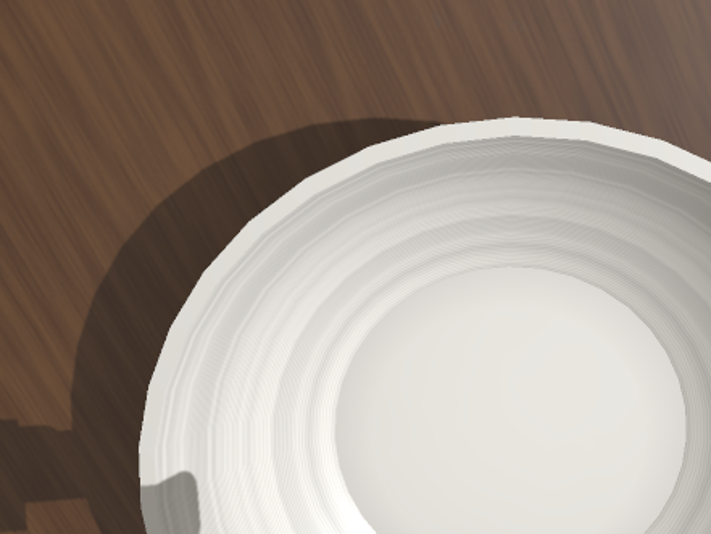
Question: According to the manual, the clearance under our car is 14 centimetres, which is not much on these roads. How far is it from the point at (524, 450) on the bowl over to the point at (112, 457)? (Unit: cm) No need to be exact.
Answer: 9 centimetres

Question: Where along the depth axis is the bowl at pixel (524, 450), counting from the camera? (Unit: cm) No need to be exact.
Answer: 20 centimetres

